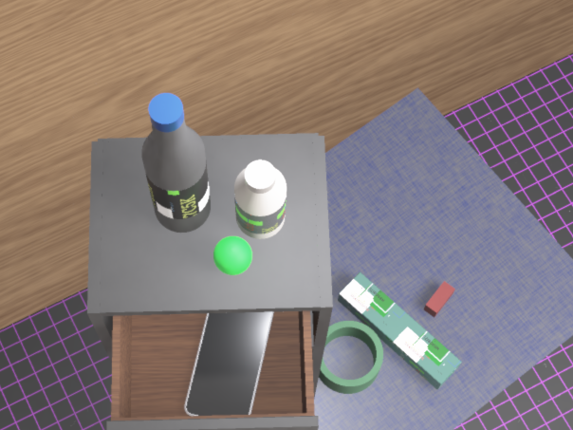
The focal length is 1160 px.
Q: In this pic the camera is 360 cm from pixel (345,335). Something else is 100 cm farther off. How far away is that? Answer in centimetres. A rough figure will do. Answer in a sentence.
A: It works out to 460 cm.
